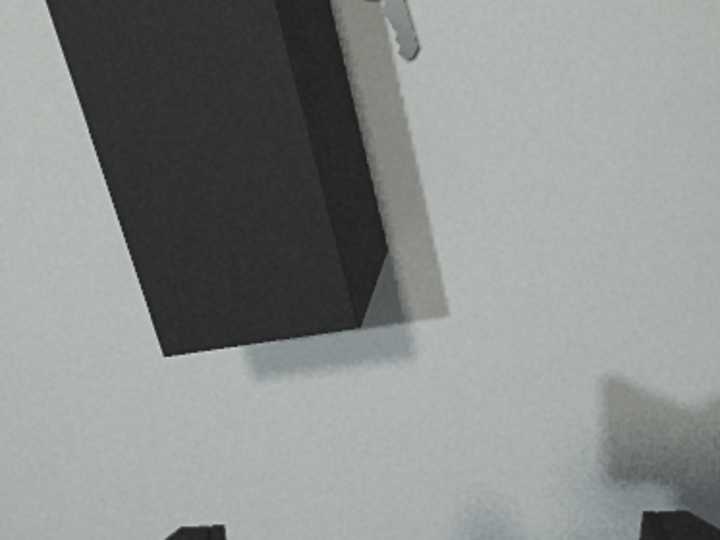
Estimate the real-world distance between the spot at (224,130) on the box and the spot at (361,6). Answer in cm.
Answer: About 8.3 cm apart.
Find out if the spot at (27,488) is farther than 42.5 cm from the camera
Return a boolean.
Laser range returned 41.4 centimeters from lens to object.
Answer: false
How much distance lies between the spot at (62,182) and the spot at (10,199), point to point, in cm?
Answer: 2.4 cm
